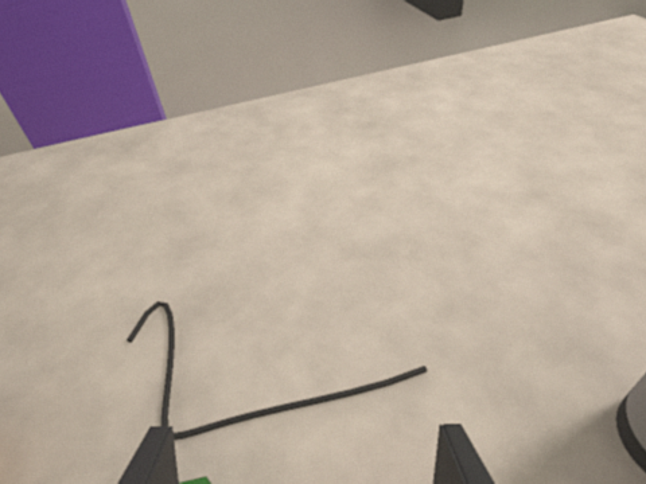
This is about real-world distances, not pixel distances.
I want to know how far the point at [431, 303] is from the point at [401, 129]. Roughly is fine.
About 26 centimetres, straight-line.
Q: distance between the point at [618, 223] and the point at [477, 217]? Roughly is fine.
Looks like 12 centimetres.
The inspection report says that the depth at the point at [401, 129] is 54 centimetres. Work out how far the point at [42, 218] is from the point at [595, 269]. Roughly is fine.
It comes to 53 centimetres.
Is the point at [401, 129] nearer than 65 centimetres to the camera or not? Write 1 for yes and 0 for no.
1
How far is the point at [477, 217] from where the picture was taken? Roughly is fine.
Depth: 42 centimetres.
